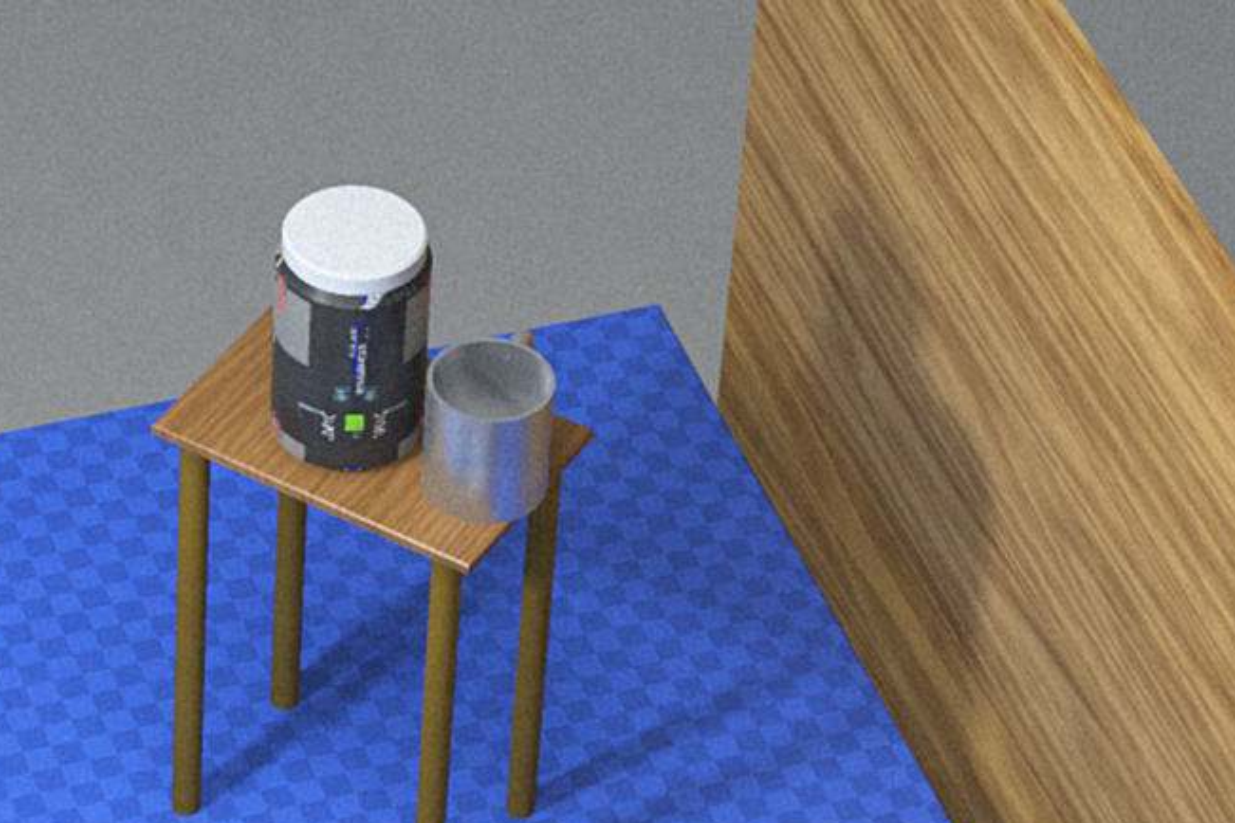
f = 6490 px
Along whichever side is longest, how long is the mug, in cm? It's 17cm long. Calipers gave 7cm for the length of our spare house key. 17cm.
